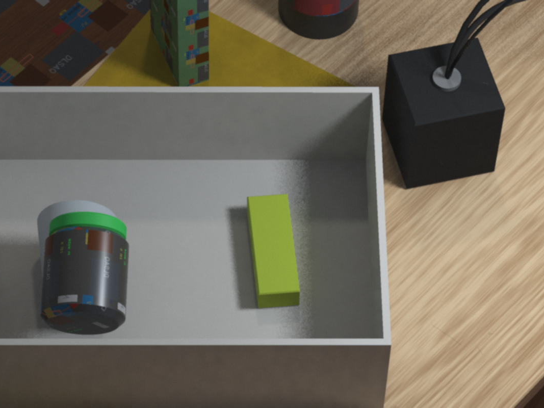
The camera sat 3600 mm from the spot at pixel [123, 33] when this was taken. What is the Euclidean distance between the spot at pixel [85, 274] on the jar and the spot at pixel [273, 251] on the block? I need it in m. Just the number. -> 0.23
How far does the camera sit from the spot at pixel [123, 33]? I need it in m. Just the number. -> 3.6
